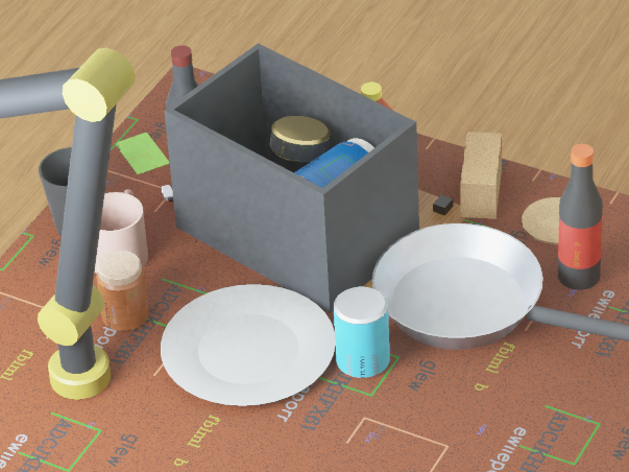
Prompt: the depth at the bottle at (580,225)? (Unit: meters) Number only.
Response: 3.71

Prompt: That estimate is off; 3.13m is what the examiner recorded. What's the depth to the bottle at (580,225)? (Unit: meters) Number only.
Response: 3.13

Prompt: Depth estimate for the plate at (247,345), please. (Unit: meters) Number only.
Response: 3.15

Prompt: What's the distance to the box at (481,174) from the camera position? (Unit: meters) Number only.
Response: 3.28

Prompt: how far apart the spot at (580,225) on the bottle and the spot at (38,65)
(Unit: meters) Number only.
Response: 1.6

